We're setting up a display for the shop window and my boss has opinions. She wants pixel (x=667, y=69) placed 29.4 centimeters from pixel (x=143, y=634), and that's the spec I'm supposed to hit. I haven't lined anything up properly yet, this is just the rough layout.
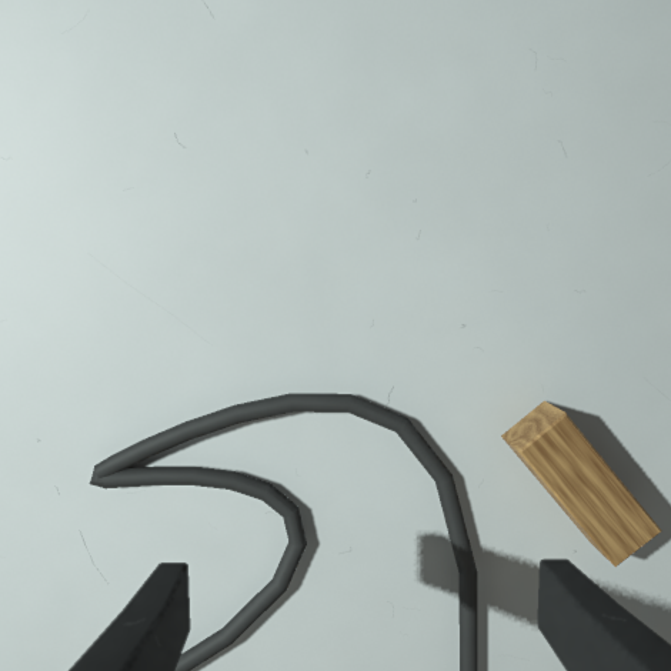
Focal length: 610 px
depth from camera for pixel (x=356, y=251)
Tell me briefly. Somewhere near 19.7 centimeters.
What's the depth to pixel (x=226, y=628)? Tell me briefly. Around 20.3 centimeters.
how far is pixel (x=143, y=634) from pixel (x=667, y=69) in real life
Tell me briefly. approx 21.2 centimeters
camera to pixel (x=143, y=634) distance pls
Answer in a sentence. The depth is 10.4 centimeters.
